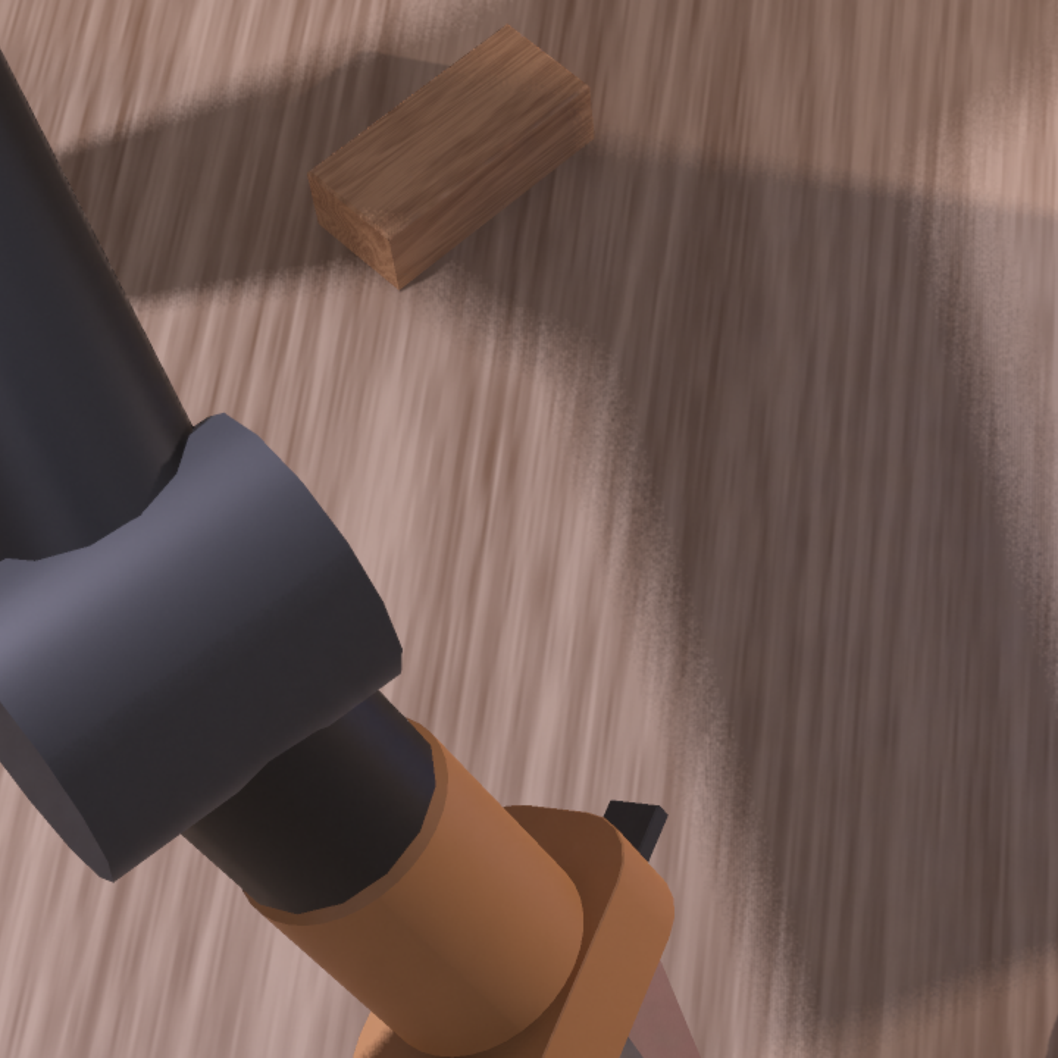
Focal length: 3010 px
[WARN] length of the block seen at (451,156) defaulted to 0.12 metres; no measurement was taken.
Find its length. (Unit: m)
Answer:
0.111
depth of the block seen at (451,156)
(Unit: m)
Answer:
1.17
